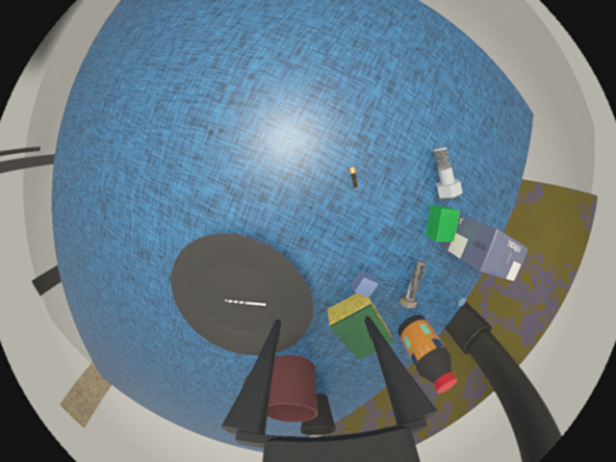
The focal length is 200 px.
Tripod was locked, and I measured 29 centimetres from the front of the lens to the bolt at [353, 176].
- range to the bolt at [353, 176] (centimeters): 29
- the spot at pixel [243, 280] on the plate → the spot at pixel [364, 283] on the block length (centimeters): 20.7
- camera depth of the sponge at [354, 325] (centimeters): 31.4
